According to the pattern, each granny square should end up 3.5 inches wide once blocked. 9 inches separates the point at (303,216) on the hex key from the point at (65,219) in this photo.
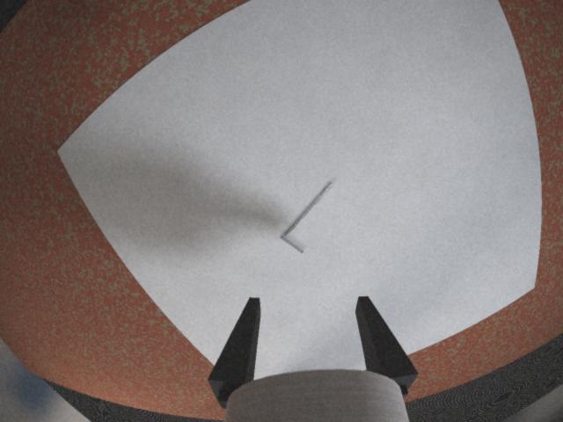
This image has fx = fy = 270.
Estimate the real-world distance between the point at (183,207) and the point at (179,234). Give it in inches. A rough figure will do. 1 inch
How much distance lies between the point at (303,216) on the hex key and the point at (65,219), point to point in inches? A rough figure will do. 9 inches
